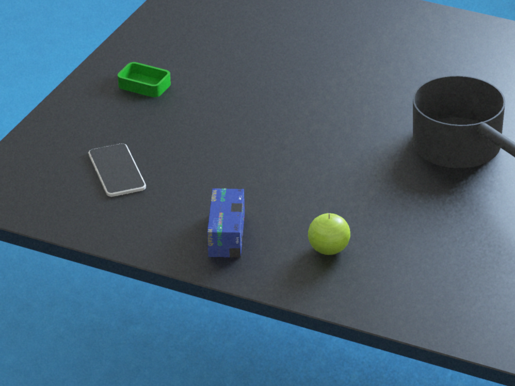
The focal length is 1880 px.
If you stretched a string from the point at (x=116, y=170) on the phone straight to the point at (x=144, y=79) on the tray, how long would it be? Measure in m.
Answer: ~0.3 metres.
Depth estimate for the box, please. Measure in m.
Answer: ~3.2 metres.
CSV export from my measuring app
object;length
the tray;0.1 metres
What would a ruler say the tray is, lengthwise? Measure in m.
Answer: 0.1 metres.
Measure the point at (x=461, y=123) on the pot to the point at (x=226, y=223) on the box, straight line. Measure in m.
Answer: ~0.5 metres.
